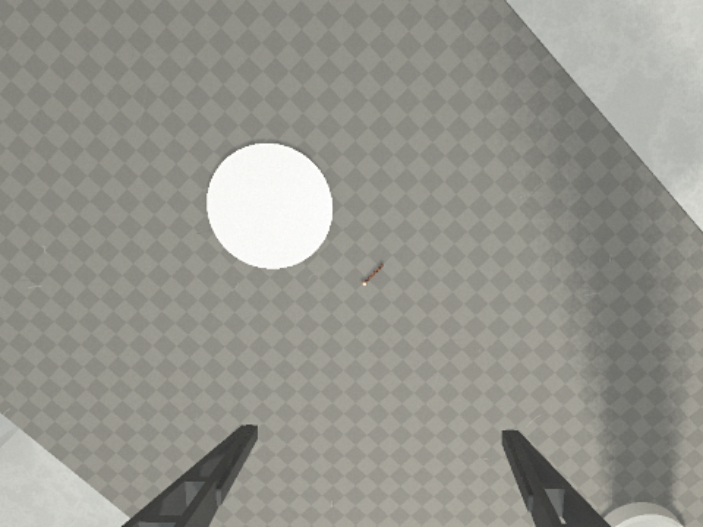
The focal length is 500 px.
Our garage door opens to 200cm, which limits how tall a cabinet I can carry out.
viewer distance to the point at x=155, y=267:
44.9cm.
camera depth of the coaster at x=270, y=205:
42.6cm.
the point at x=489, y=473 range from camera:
46.3cm.
